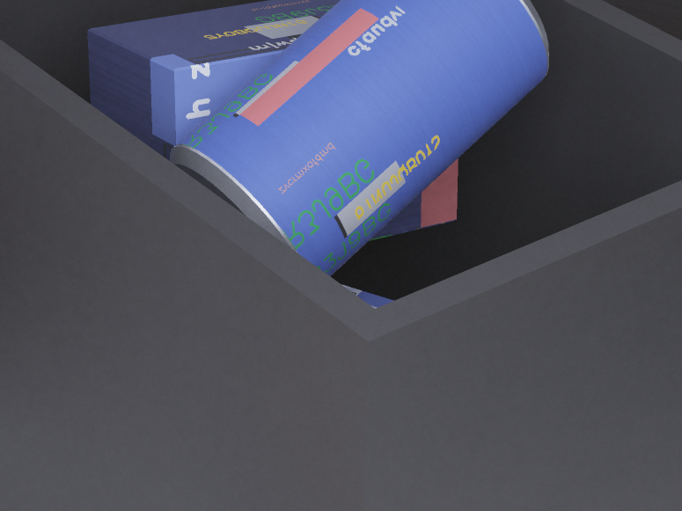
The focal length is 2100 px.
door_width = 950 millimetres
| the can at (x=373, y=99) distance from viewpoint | 673 millimetres |
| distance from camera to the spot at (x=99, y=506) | 745 millimetres |
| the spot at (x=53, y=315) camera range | 724 millimetres |
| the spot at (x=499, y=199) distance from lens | 816 millimetres |
